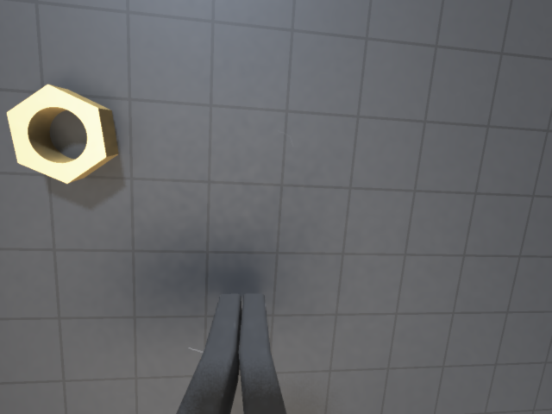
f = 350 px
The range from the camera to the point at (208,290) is 5.4 in.
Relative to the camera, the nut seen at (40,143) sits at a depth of 4.4 in.
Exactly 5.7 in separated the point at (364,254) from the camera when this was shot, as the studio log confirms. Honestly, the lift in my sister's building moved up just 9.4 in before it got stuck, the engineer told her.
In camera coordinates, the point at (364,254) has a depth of 5.7 in.
